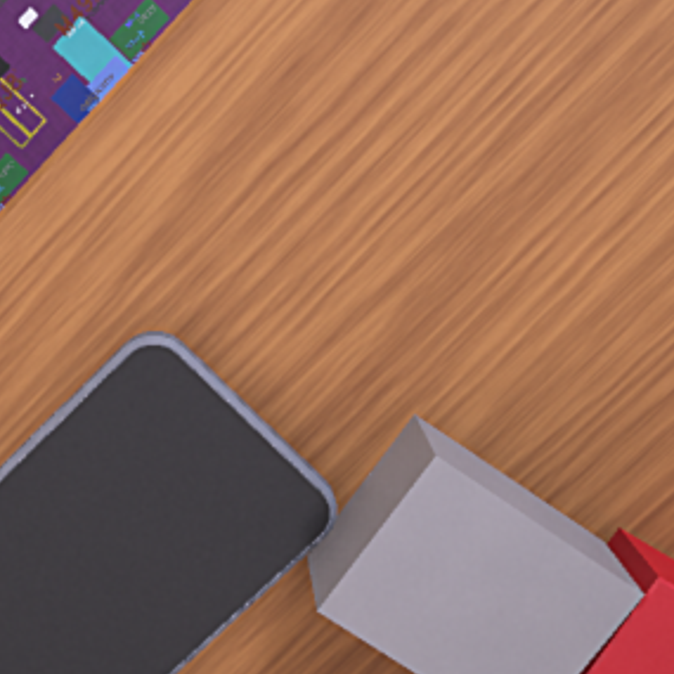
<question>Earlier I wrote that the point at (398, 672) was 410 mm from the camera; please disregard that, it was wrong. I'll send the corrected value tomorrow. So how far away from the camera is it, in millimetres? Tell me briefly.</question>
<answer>Somewhere near 357 mm.</answer>
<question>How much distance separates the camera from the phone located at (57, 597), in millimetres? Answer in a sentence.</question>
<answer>The phone located at (57, 597) sits about 333 mm away.</answer>
